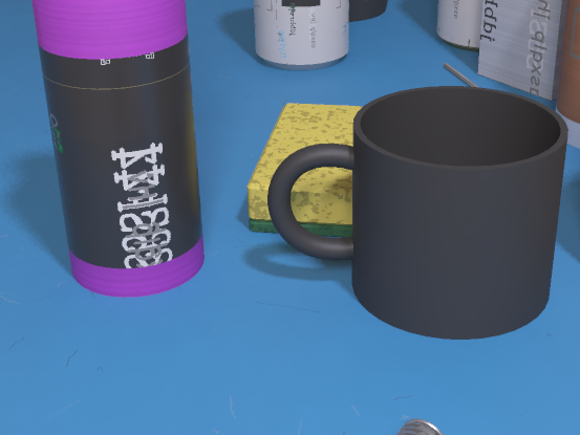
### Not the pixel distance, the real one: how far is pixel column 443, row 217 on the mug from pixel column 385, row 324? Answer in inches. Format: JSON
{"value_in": 2.4}

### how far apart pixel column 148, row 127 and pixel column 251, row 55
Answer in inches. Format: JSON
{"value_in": 13.1}

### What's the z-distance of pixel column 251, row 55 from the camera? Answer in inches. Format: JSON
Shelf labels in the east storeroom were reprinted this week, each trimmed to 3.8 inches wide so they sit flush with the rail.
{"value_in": 28.7}

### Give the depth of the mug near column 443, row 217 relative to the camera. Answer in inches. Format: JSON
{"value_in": 15.1}

